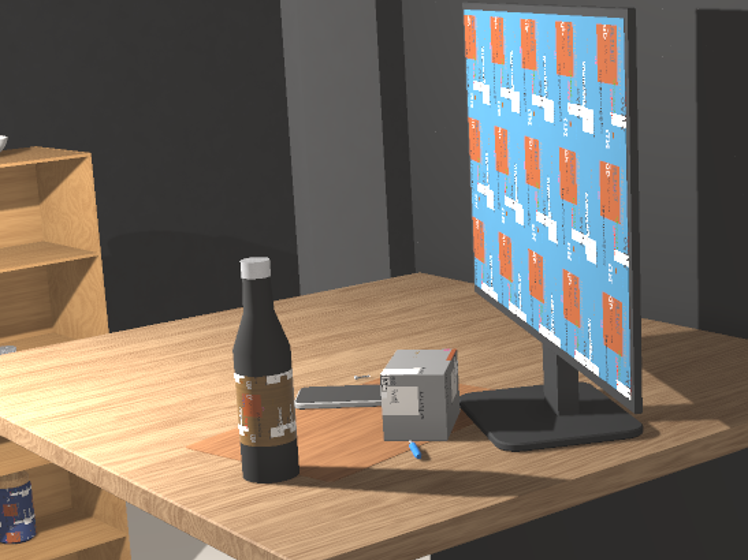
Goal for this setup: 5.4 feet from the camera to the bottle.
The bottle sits 5.1 feet from the camera.
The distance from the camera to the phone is 6.1 feet.
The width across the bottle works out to 0.2 feet.
